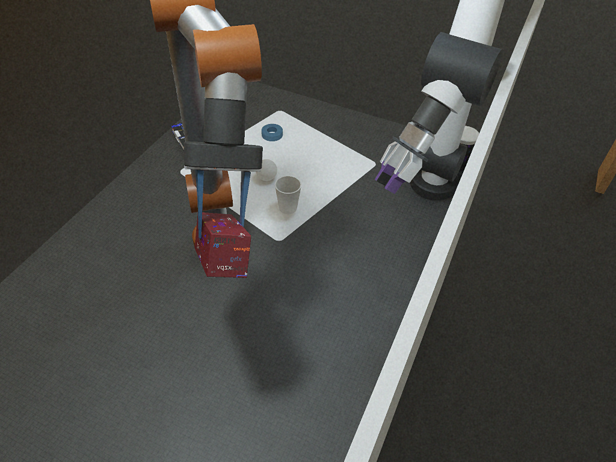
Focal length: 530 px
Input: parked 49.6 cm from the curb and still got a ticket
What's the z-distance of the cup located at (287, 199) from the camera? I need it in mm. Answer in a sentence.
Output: The camera is separated from the cup located at (287, 199) by 1405 millimetres.
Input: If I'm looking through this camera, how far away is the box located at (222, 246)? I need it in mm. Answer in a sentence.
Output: The camera sees the box located at (222, 246) at a depth of 838 millimetres.
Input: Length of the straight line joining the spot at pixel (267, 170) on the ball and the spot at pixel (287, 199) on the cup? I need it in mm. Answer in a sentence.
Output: A straight line from the spot at pixel (267, 170) on the ball to the spot at pixel (287, 199) on the cup would be 145 millimetres long.
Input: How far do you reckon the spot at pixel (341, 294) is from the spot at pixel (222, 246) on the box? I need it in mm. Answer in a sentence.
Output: A string stretched from the spot at pixel (222, 246) on the box to the spot at pixel (341, 294) would measure 508 millimetres.
